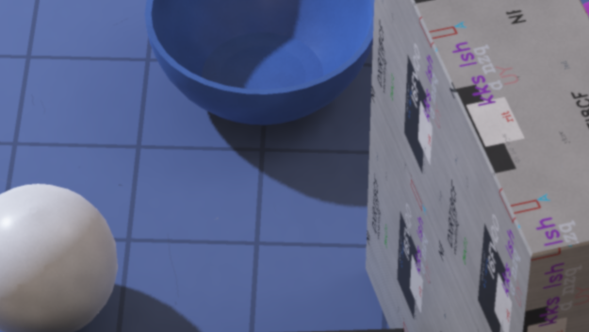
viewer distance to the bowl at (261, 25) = 115 cm
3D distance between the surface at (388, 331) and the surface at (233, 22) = 23 cm
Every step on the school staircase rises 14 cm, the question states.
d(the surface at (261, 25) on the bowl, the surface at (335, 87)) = 9 cm
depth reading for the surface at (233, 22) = 115 cm
